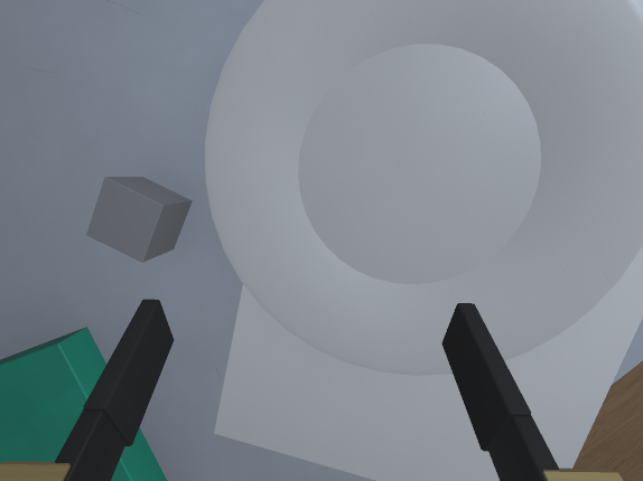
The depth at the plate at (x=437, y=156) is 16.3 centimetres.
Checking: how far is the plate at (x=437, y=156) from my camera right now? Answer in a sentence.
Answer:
The camera is 16.3 centimetres from the plate at (x=437, y=156).
